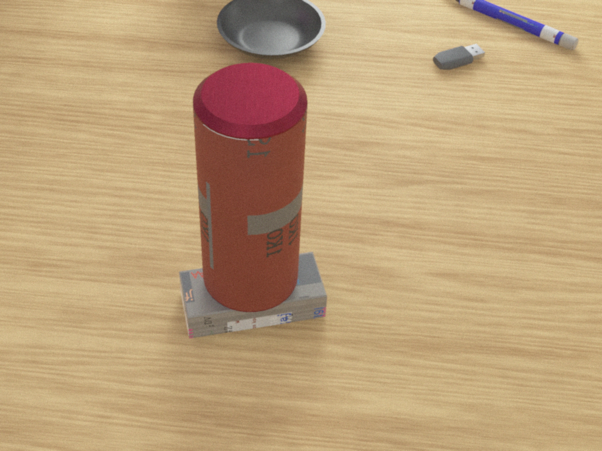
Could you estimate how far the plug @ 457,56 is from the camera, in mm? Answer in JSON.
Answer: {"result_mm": 694}
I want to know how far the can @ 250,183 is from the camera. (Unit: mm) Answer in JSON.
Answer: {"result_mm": 433}
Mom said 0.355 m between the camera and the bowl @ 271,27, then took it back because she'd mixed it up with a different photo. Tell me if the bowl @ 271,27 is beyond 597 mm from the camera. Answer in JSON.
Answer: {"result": true}
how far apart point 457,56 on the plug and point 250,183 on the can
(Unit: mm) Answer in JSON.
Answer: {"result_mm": 314}
